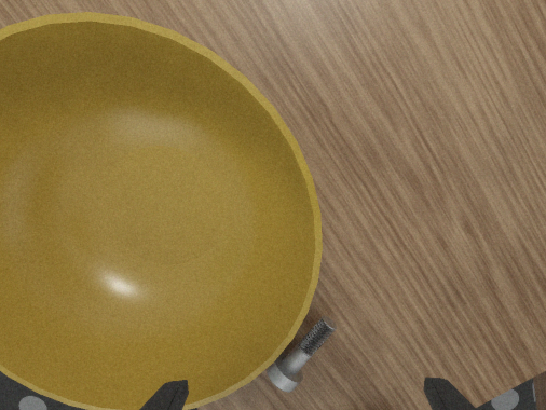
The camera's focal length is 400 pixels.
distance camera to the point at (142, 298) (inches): 10
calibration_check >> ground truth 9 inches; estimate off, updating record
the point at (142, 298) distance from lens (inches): 9
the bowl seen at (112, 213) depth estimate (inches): 9
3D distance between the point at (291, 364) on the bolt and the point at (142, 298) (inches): 4
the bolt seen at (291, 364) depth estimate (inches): 9
